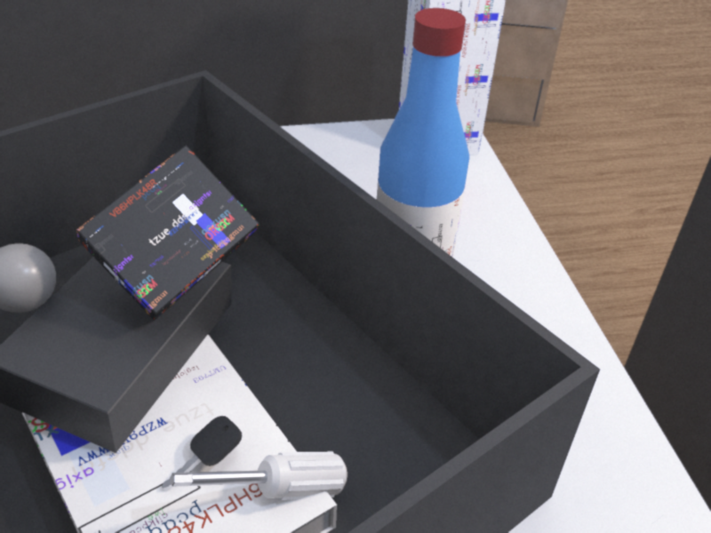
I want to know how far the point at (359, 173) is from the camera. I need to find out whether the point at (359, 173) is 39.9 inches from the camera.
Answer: About 28.6 inches
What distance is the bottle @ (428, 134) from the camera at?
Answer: About 18.6 inches
